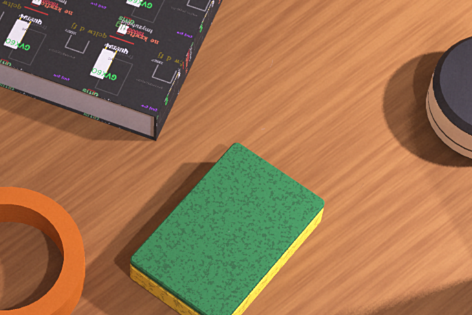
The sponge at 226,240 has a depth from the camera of 99 cm.
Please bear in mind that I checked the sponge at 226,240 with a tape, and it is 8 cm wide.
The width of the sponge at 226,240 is 8 cm.
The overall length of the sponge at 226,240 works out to 12 cm.
